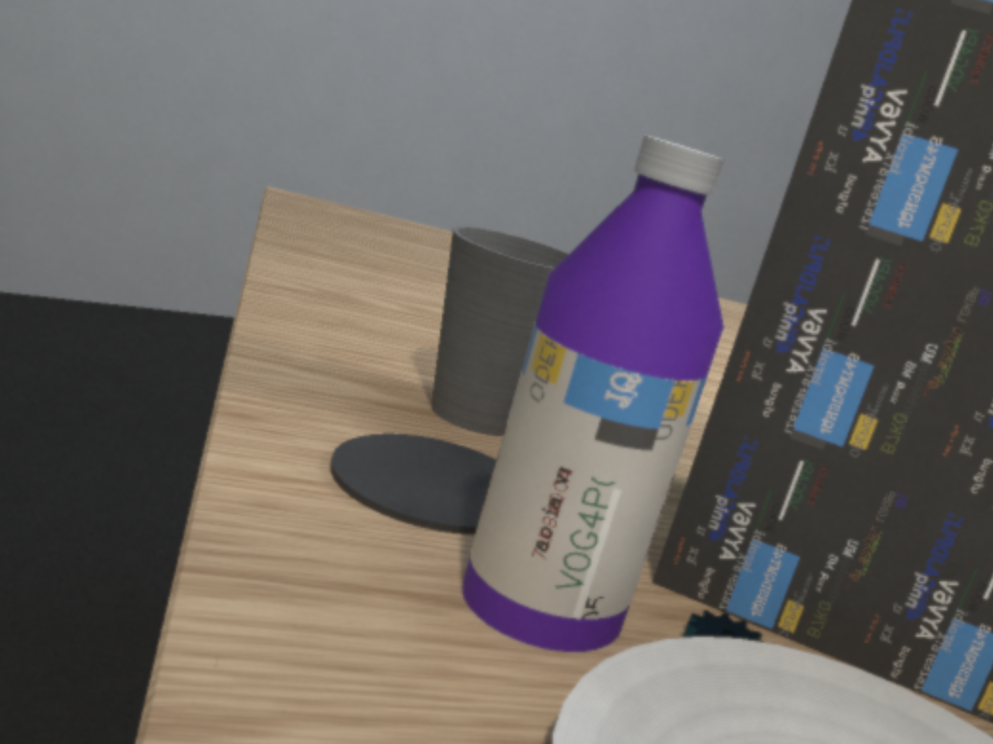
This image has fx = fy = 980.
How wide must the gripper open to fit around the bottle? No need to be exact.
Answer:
roughly 7 centimeters
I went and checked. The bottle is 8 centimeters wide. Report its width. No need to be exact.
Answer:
8 centimeters
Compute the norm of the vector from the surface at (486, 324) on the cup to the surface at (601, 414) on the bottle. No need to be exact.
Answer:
roughly 26 centimeters
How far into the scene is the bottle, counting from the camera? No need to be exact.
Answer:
roughly 42 centimeters
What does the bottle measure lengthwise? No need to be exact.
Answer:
roughly 23 centimeters
